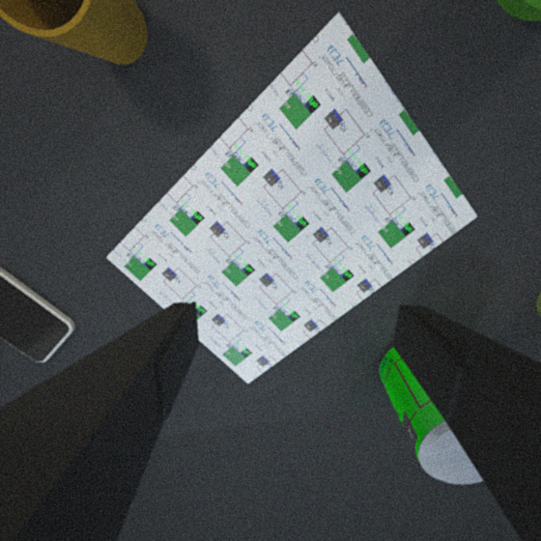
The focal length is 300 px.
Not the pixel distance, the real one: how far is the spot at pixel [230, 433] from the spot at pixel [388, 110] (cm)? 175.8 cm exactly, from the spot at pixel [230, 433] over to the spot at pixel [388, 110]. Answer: The direct distance between the spot at pixel [230, 433] and the spot at pixel [388, 110] works out to 175.8 cm.
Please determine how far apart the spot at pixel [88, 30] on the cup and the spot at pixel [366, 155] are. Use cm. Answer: Taking depth into account, the spot at pixel [88, 30] on the cup and the spot at pixel [366, 155] are 21.8 cm apart.
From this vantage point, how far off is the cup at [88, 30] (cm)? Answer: The camera is separated from the cup at [88, 30] by 17.6 cm.
